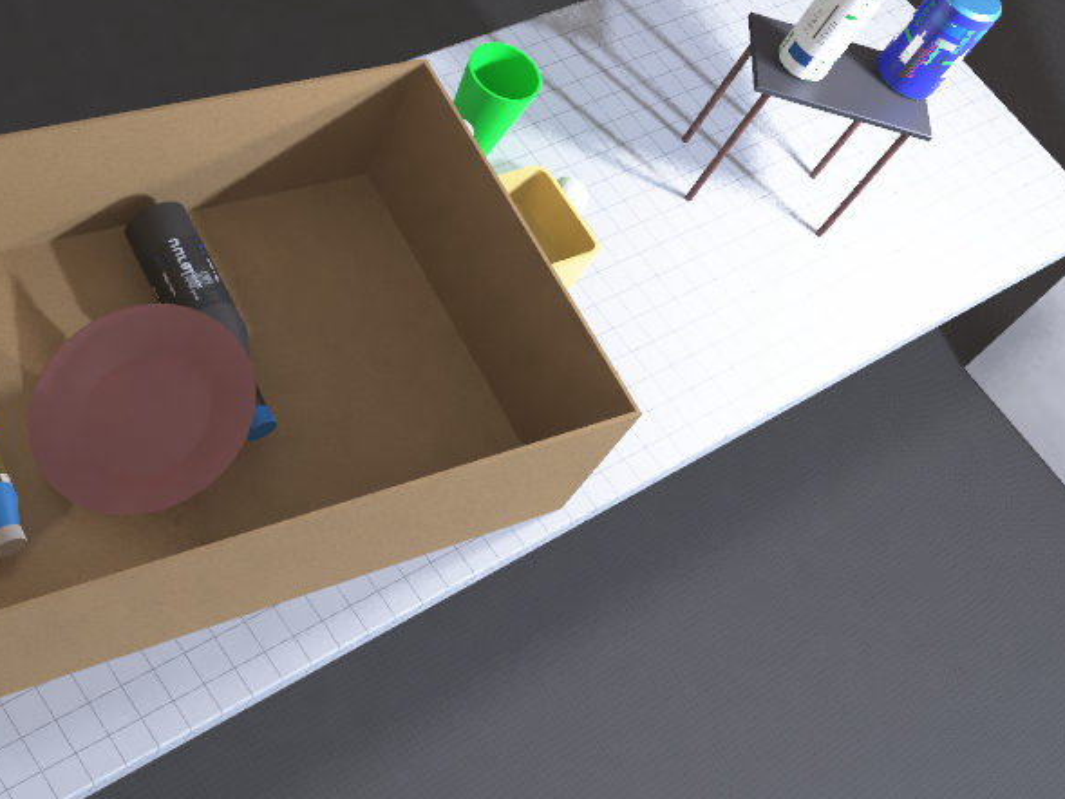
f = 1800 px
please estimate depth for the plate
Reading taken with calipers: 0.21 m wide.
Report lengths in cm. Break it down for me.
Physical size = 21.0 cm (as stated)
Opposite edges: (60, 491), (223, 327)
Apparent size = sqrt((223 - 60)^2 + (491 - 327)^2) = 231 px
Depth = focal length * physical size / apparent size = 1800 * 21.0 / 231 = 163.6 cm
